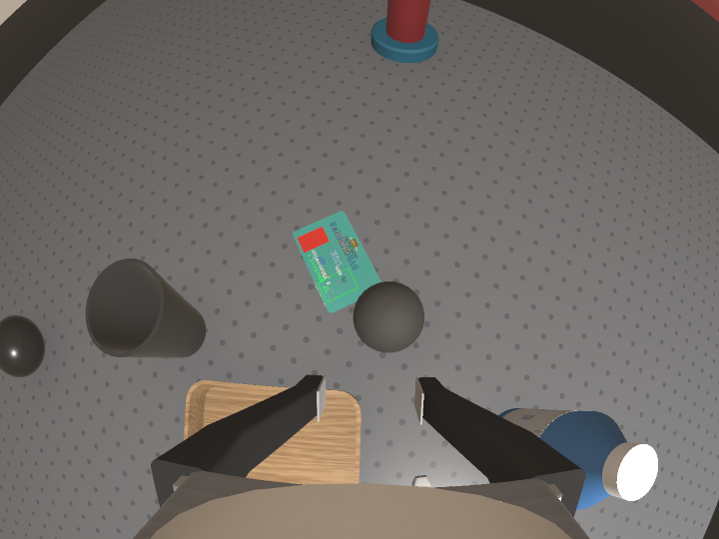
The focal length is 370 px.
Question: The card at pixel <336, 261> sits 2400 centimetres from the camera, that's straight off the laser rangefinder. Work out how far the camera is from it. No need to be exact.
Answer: That 2400 centimetres doesn't fit this picture. I'd estimate 34 centimetres.

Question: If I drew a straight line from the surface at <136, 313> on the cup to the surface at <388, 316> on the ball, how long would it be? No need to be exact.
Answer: 21 centimetres

